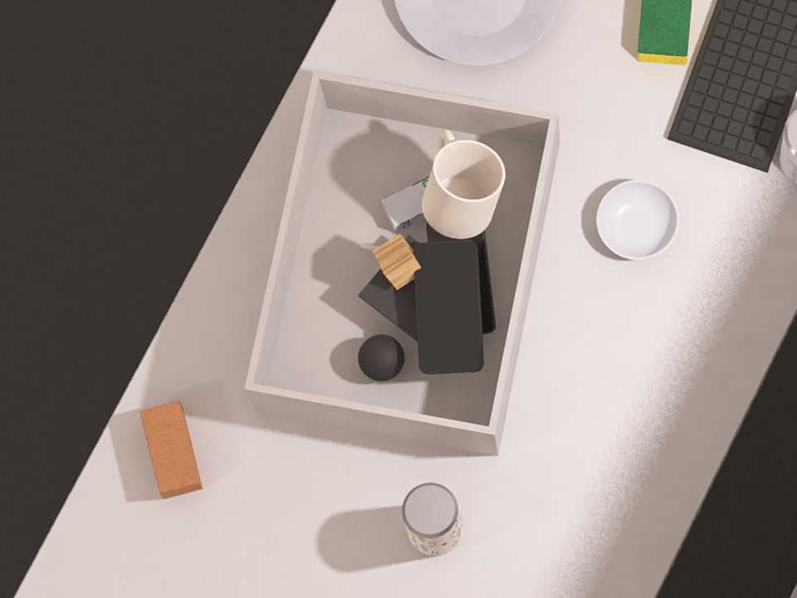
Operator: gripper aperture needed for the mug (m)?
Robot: 0.09 meters
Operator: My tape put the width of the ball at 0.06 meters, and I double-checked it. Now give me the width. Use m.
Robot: 0.06 meters
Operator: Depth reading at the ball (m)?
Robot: 4.32 meters
